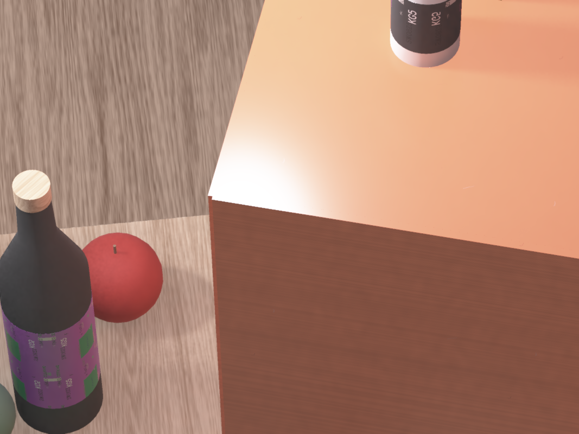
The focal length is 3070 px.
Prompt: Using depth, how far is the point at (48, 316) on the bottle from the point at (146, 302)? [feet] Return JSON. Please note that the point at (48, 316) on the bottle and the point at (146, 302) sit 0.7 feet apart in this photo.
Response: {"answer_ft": 0.7}

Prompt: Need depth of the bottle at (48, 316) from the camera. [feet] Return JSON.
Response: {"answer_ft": 9.4}

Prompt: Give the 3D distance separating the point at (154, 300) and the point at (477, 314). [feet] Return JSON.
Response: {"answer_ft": 2.3}

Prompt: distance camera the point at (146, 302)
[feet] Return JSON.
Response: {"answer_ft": 10}

